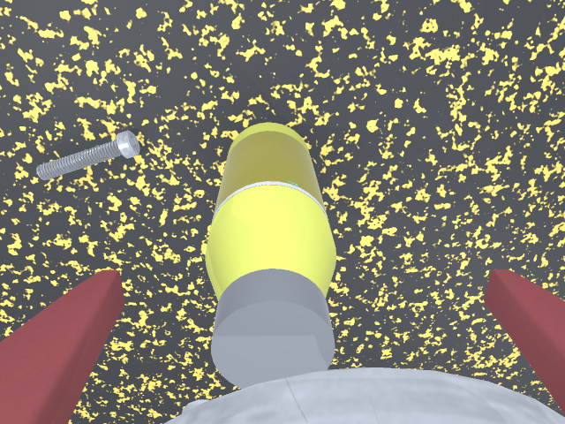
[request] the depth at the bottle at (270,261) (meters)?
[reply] 0.115 metres
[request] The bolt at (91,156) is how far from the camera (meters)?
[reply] 0.207 metres
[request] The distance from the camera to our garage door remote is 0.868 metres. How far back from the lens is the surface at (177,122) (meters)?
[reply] 0.211 metres
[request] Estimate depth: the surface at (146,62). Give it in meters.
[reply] 0.199 metres
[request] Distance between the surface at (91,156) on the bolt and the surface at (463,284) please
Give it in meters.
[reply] 0.217 metres
